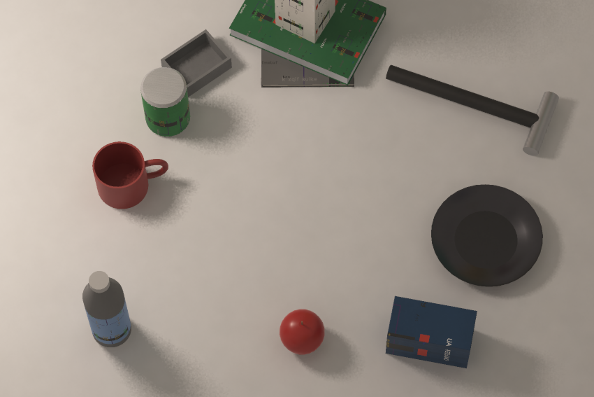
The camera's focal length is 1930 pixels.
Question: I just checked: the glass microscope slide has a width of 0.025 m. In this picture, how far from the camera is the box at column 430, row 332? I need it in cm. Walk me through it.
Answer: True size ≈ 12.8 cm
Endpoints: (389, 324), (472, 339)
Size in the image = sqrt((472 - 389)^2 + (339 - 324)^2) = 84 px
Depth = focal length * true size / size in the image = 1930 * 12.8 / 84 = 294.1 cm
